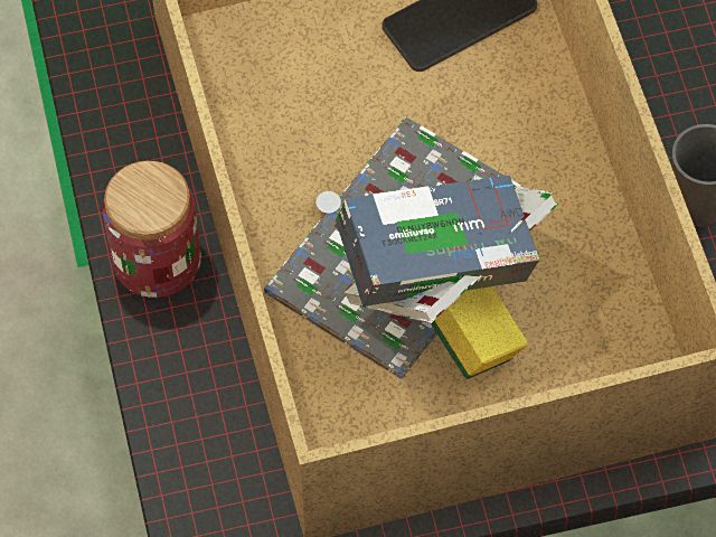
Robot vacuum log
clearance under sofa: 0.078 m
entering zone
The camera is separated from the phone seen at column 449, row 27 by 2.8 m.
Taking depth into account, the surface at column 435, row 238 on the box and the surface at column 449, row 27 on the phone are 0.34 m apart.
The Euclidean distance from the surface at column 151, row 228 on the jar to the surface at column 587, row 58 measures 0.47 m.
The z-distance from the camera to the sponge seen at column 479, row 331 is 2.57 m.
